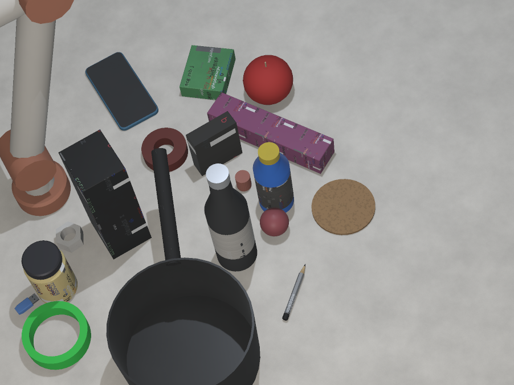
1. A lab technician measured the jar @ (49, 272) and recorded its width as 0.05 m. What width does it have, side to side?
0.05 m.
